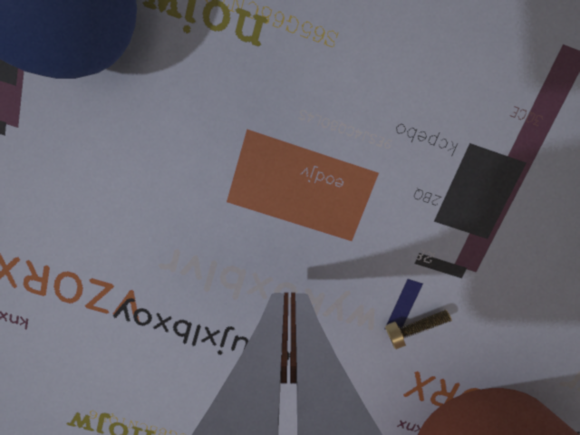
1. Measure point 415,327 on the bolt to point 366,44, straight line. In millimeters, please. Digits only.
103
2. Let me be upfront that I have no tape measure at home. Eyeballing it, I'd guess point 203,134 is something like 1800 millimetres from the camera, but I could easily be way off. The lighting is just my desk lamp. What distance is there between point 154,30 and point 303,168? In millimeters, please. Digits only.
65
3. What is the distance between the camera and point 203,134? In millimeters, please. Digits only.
116
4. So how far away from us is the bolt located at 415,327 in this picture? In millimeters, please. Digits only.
129
